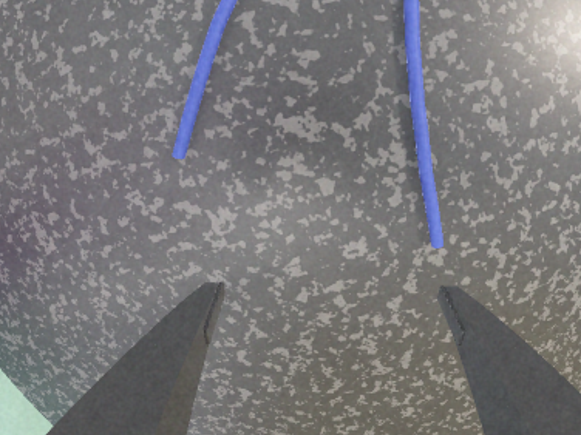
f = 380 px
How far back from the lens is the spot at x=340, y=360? Approx. 23.2 cm.
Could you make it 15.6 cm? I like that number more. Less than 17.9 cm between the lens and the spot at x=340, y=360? No.
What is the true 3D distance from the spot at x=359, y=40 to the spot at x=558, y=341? Approx. 24.1 cm.
